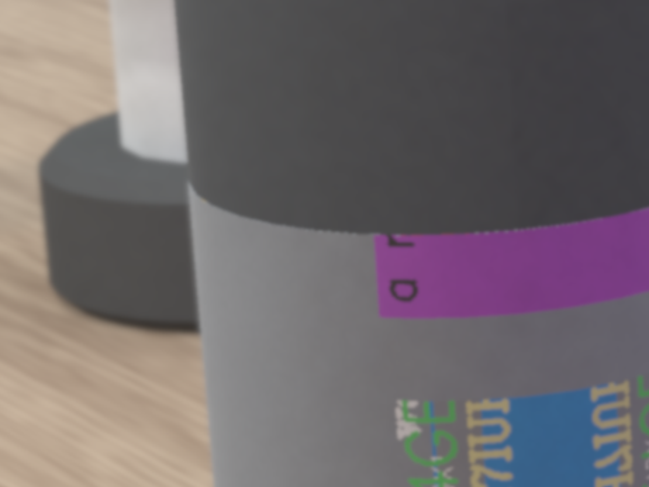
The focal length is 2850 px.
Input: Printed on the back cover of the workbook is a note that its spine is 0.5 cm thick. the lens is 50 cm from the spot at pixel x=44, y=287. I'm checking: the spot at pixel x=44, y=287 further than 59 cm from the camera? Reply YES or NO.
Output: NO
